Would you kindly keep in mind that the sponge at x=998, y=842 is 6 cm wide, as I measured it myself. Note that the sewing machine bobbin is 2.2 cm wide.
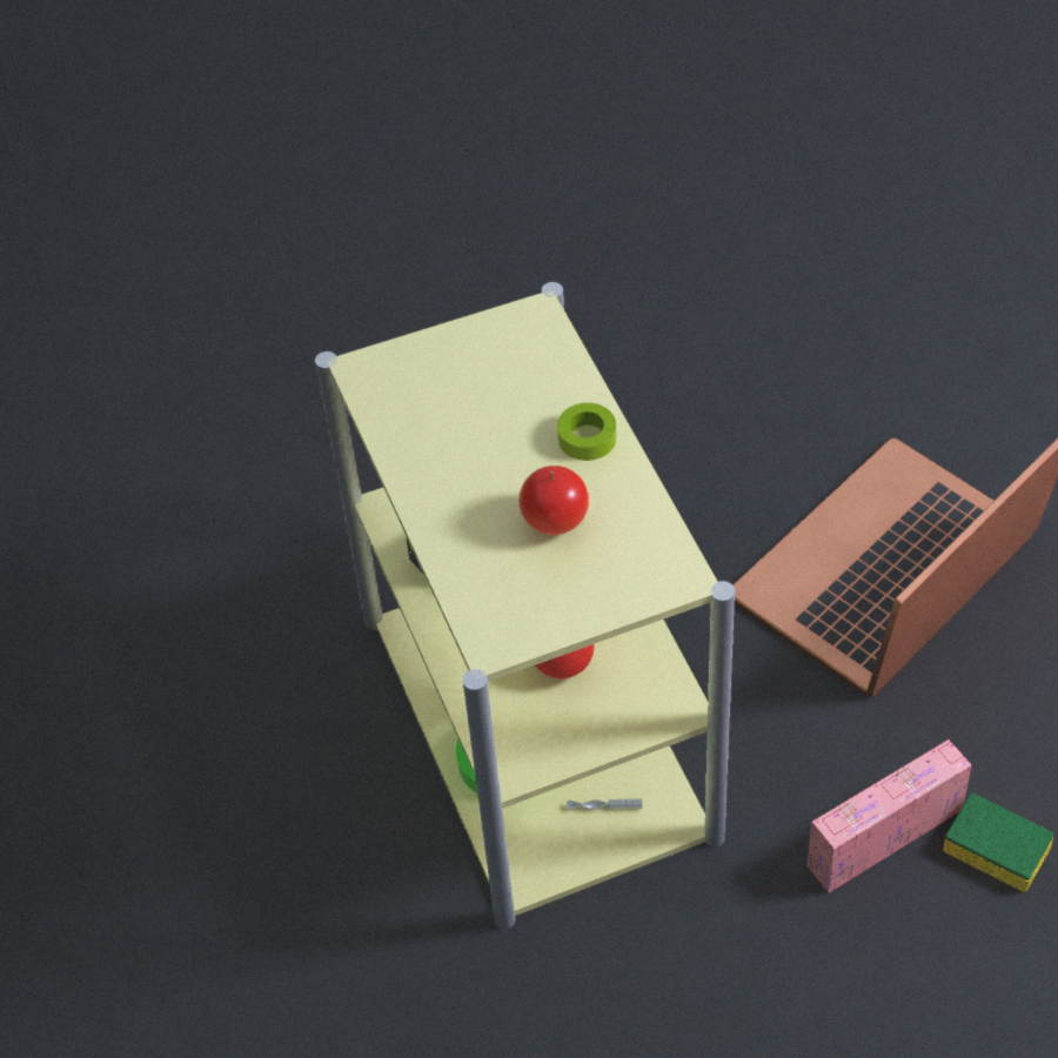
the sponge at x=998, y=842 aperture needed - 6 cm.
